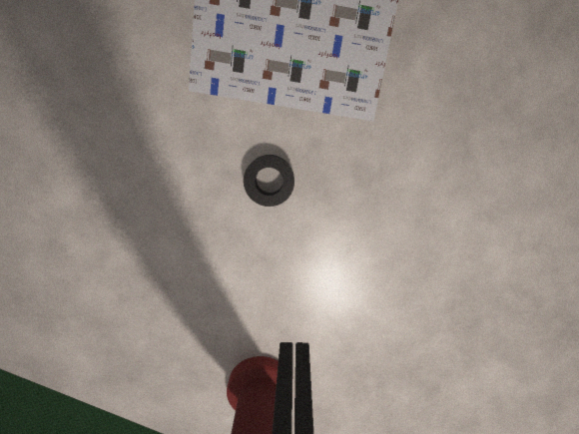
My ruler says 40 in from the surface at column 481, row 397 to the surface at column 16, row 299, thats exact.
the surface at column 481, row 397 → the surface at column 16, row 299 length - 40 in
